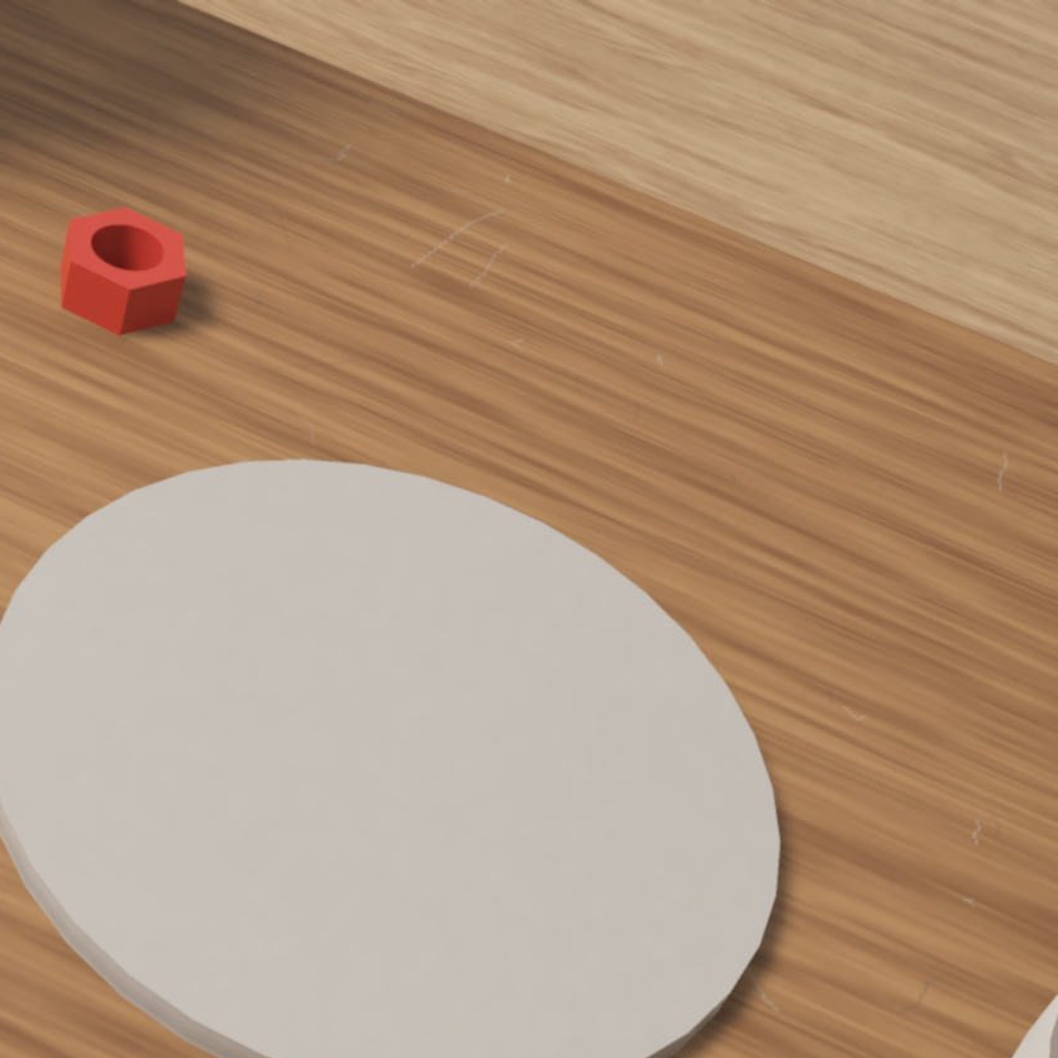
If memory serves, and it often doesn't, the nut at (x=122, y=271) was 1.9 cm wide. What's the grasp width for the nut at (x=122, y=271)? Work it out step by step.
Depth ≈ 31.5 cm
Endpoints: (61, 271), (185, 271)
Apparent size = 185 − 61 = 124 px
Focal length ≈ 2300 px
Actual size = depth × apparent size ÷ focal length = 31.5 × 124 ÷ 2300 = 1.7 cm
